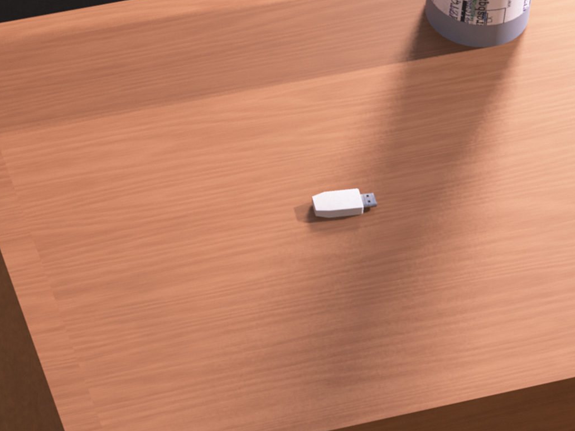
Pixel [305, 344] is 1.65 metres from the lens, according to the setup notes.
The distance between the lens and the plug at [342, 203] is 1.71 metres.
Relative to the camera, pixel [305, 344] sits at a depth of 1.65 metres.
